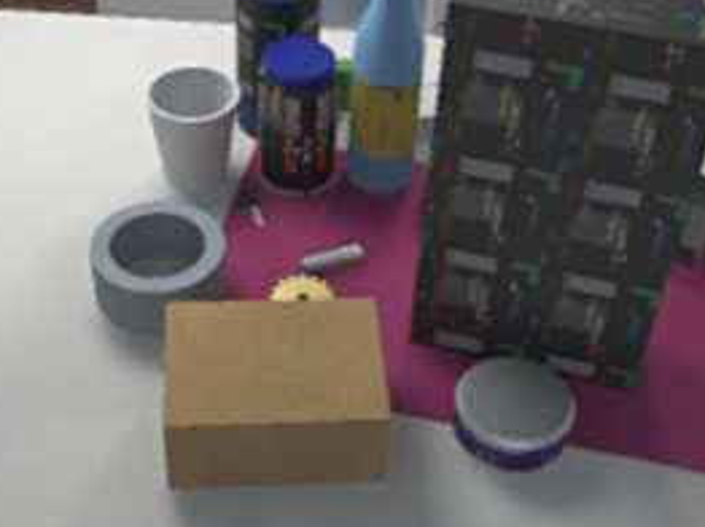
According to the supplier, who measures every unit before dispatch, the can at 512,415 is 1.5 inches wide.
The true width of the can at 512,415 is 1.5 inches.
